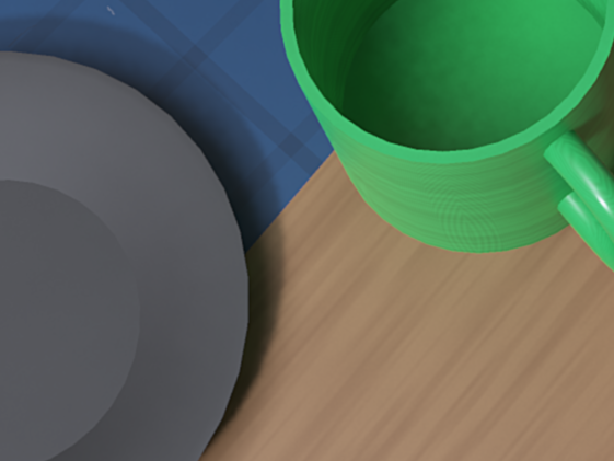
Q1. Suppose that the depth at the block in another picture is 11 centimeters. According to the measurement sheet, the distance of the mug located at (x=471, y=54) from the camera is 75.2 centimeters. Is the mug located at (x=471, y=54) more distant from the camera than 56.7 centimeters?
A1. yes

